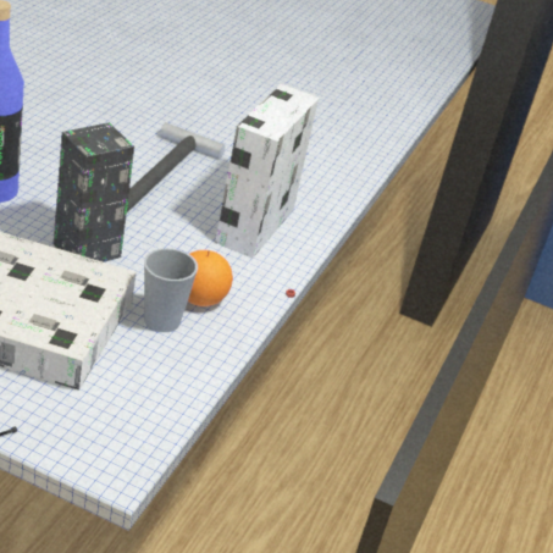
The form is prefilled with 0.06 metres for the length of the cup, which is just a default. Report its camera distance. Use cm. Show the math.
Real size ≈ 11.1 cm
Edge pixels: (170, 248), (170, 331)
Size in pixels = 331 - 248 = 83 px
Focal length ≈ 1130 px
Distance = focal length · real size / size in pixels = 1130 · 11.1 / 83 = 151.1 cm
